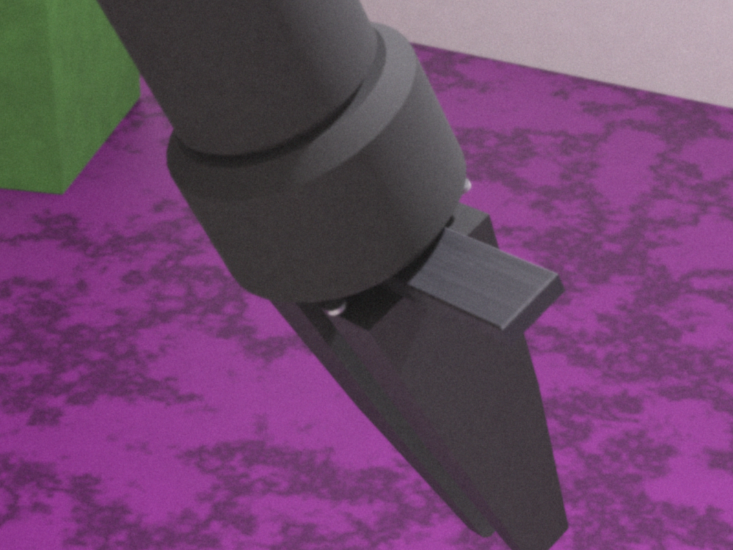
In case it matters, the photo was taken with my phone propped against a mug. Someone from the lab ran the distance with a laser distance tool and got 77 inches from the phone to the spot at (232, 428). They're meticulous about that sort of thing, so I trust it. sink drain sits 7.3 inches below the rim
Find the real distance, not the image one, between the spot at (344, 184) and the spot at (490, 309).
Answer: 1.3 inches
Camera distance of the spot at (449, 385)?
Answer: It's 13.1 inches away.
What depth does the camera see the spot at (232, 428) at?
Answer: The stated value is 77 inches.
